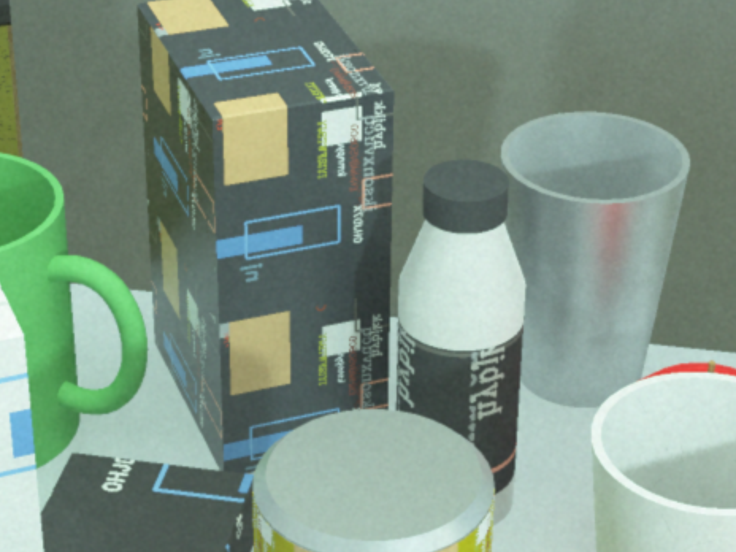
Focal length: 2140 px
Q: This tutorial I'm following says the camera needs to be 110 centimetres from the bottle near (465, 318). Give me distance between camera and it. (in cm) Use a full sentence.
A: The camera sees the bottle near (465, 318) at a depth of 75 cm.
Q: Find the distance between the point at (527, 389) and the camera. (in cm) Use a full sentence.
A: The camera sees the point at (527, 389) at a depth of 88.2 cm.
